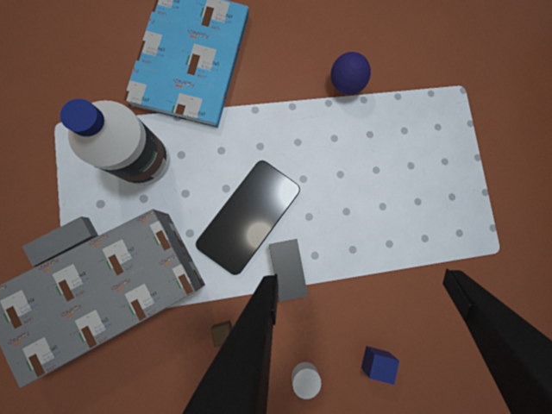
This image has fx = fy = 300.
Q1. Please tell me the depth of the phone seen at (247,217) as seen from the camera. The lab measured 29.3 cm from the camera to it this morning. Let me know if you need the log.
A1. 29.3 cm

